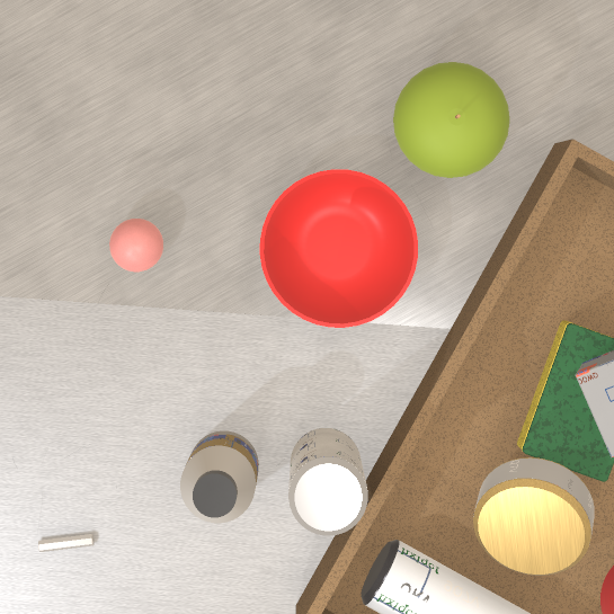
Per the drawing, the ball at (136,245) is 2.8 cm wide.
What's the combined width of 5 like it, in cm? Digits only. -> 14
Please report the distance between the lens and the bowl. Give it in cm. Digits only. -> 79.3
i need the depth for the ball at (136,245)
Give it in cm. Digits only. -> 76.7
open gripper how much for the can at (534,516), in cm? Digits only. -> 6
